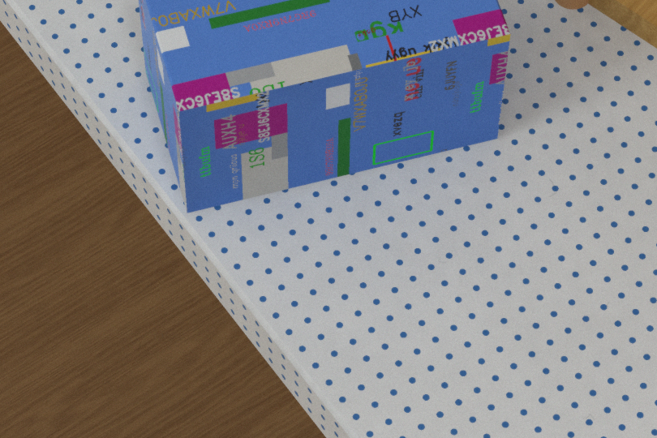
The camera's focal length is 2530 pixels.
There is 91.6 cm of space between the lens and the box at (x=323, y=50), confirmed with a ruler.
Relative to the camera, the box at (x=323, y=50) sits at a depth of 91.6 cm.
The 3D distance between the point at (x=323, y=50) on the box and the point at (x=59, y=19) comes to 14.4 cm.
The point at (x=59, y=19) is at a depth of 101.2 cm.
